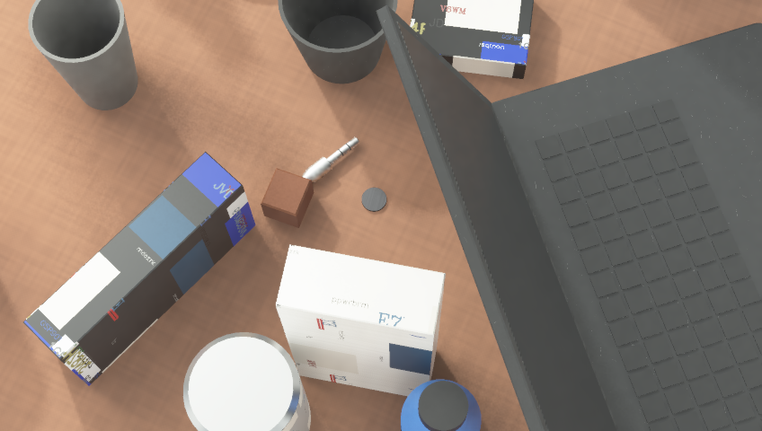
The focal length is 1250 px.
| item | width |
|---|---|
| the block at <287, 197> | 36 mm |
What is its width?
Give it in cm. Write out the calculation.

Real size = 3.6 cm (from the question)
Answer: 3.6 cm
